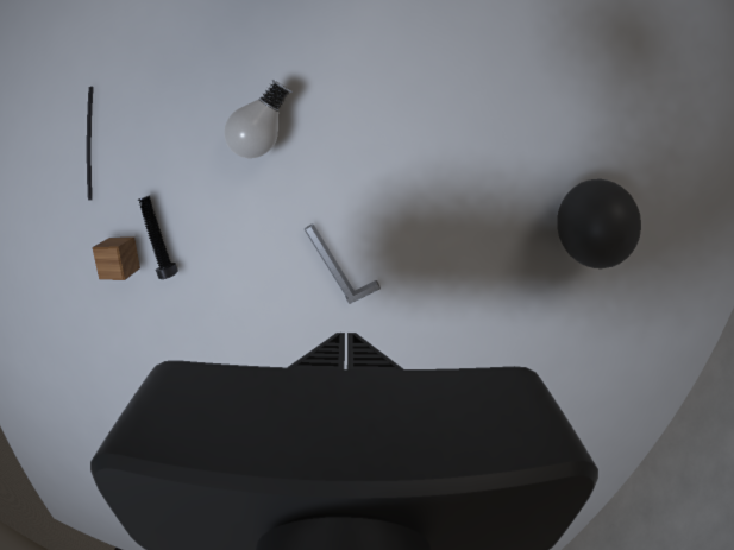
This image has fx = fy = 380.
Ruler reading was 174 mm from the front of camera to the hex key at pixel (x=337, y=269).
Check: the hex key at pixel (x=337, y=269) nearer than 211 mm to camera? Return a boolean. true
